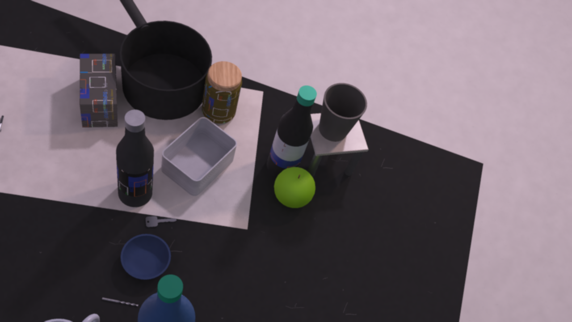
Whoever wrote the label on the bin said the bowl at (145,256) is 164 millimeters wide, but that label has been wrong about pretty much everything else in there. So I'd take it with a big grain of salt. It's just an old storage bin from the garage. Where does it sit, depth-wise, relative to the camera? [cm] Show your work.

Real span: about 8.1 cm
Edge pixels: (120, 256), (170, 256)
Span in the image = 170 - 120 = 50 px
Focal length: about 670 px
Depth = focal length * real span / span in the image = 670 * 8.1 / 50 = 108.5 cm
